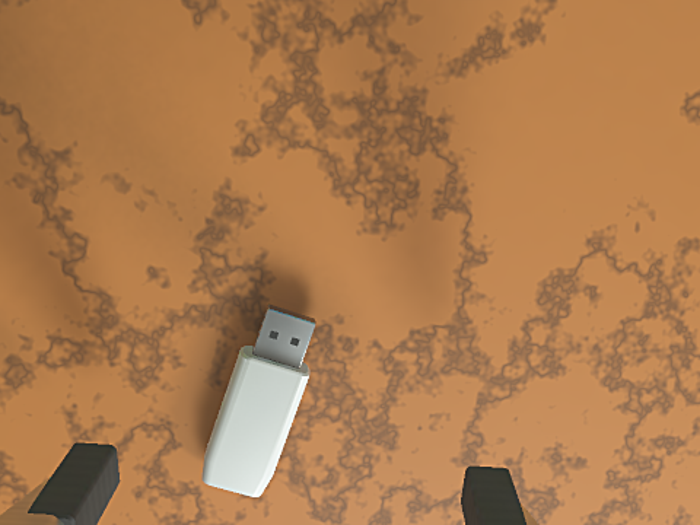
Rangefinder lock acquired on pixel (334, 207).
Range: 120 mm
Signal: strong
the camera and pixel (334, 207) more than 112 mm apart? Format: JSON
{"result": true}
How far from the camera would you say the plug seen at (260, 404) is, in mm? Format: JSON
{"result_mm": 119}
